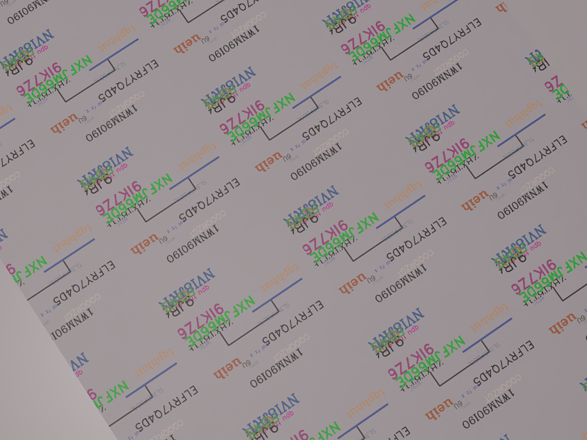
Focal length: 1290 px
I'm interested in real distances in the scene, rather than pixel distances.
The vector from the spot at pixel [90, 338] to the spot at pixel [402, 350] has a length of 11 centimetres.
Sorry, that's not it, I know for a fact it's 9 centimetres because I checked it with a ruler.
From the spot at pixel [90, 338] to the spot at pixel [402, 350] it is 9 centimetres.
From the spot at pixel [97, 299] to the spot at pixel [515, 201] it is 13 centimetres.
